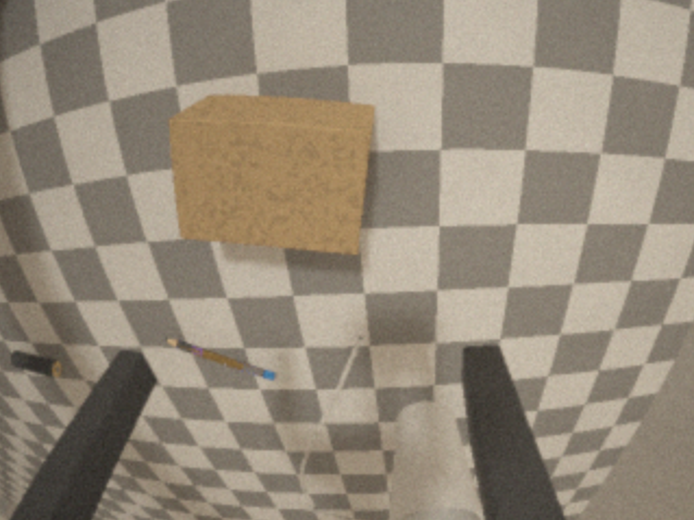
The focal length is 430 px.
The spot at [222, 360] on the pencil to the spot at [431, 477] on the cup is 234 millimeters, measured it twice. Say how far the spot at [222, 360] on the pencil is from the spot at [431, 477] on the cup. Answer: 234 millimeters
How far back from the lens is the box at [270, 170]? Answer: around 243 millimeters
